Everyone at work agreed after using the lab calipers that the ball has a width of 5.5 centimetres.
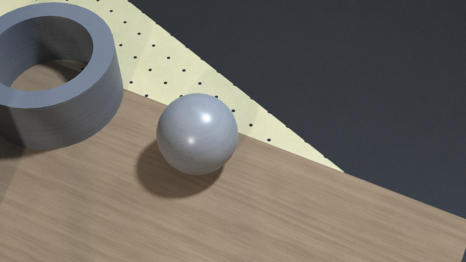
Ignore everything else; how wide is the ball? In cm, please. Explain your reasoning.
Actual size: about 5.5 cm (from the question)
No estimate is needed, so the answer is 5.5 cm.
